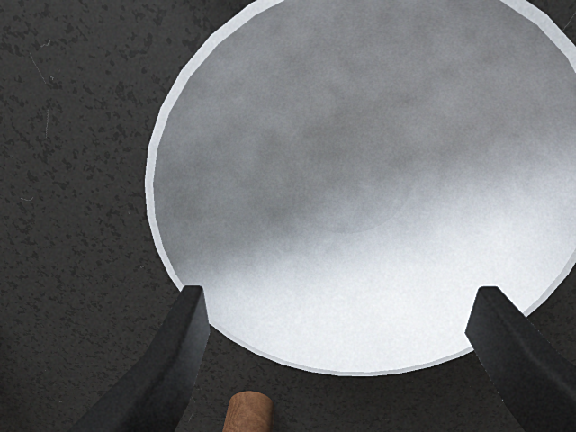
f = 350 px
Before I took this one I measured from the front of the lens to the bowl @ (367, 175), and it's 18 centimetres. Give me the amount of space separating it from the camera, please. 18 centimetres
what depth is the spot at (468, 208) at about 17.1 centimetres
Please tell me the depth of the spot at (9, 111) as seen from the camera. about 18.1 centimetres
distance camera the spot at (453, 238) about 17.8 centimetres
